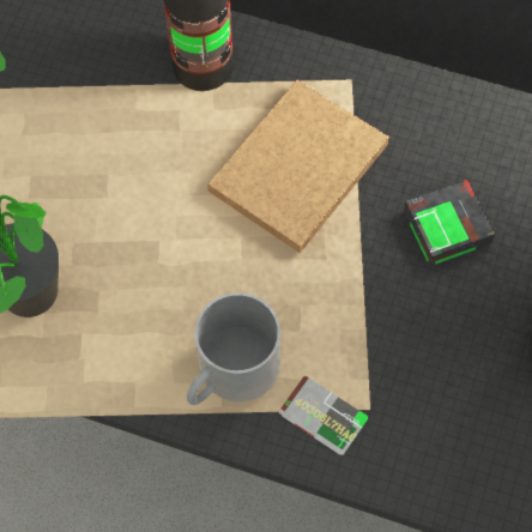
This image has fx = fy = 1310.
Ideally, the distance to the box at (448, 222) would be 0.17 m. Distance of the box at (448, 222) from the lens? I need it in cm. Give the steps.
True size ≈ 8.5 cm
Opposite edges: (414, 234), (482, 210)
Size in pixels = sqrt((482 - 414)^2 + (234 - 210)^2) = 72 px
Depth = focal length * true size / size in pixels = 1310 * 8.5 / 72 = 154.7 cm
